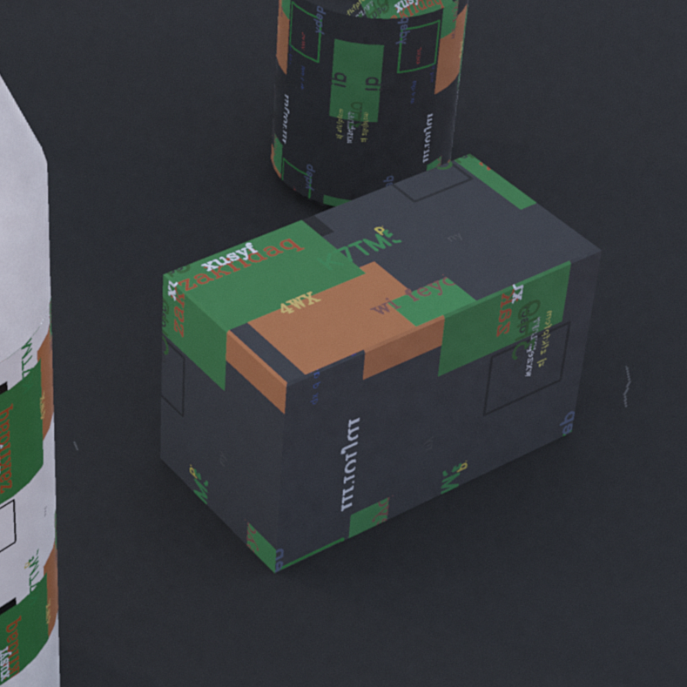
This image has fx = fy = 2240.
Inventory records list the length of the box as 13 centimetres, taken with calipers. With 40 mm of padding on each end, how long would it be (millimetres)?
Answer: Going by the figure you gave, it's 210 mm.
